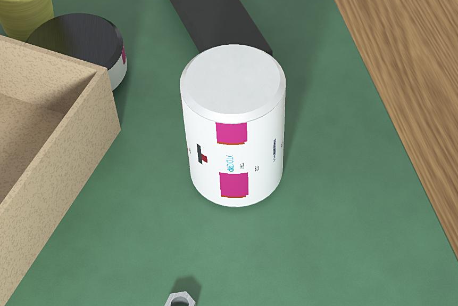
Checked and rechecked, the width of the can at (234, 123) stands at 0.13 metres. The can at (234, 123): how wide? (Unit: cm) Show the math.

Physical span ~ 13.0 cm (given)
So the width is 13.0 cm.
